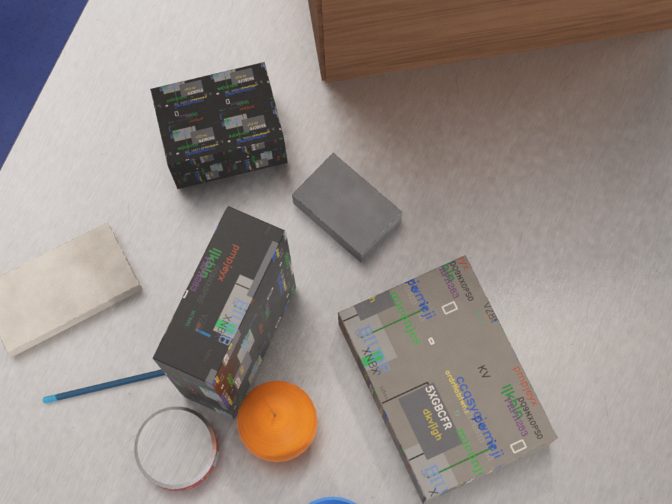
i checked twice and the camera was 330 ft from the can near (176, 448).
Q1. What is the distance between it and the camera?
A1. It looks closer to 4 ft, so I'd double-check that 330 ft.

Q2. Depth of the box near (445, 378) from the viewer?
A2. I'd estimate 4 ft.

